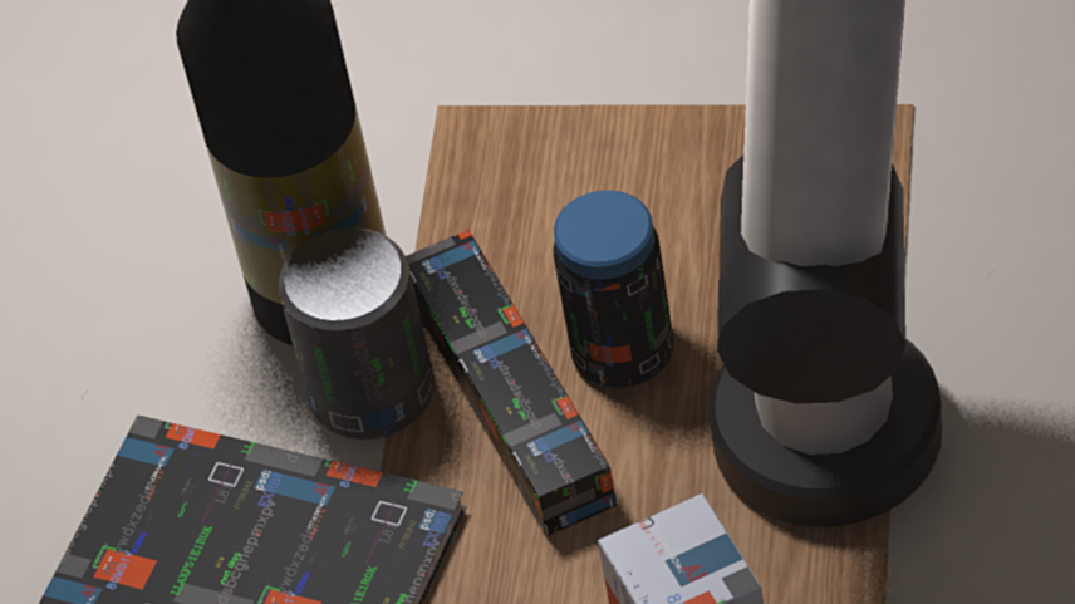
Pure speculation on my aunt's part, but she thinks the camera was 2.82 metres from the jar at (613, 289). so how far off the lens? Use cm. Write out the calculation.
Physical size ≈ 6.0 cm
Edge pixels: (560, 297), (665, 280)
Size in the image = √((665 − 560)² + (297 − 280)²) = 106 px
Focal length ≈ 3720 px
Distance from the camera = focal length × physical size ÷ size in the image = 3720 × 6.0 ÷ 106 = 210.6 cm
